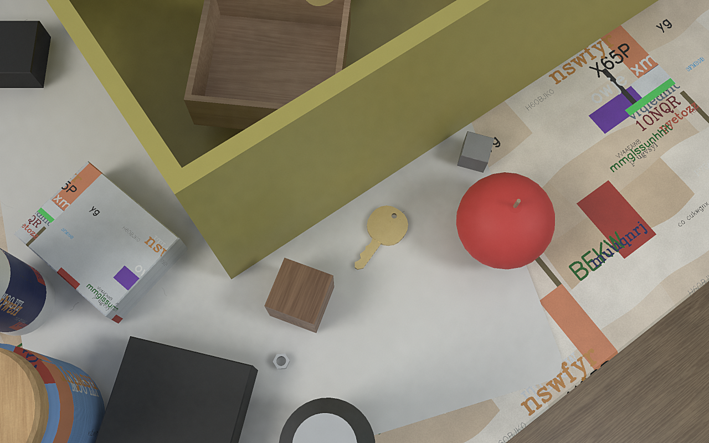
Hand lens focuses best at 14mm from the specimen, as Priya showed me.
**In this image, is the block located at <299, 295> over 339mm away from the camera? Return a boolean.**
true

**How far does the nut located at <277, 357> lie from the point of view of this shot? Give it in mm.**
470mm

